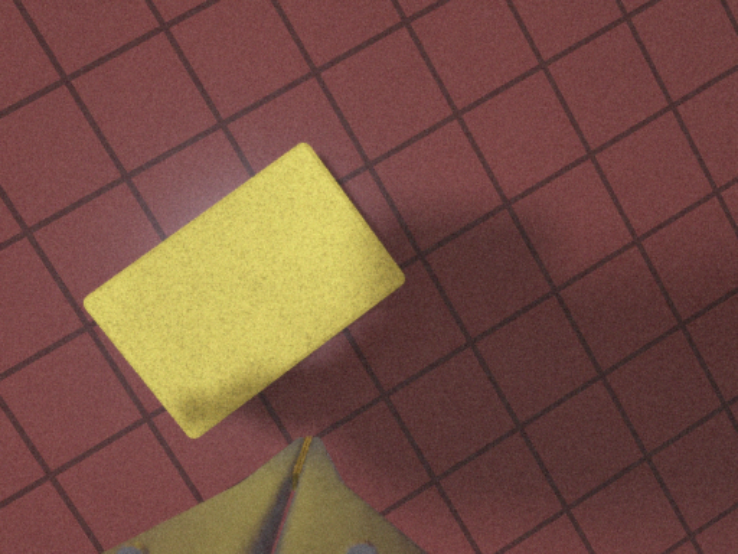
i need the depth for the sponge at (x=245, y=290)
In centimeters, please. 16.5 centimeters
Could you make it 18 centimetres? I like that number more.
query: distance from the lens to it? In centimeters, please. 16.5 centimeters
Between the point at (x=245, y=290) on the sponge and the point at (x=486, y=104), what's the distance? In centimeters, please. 14.5 centimeters
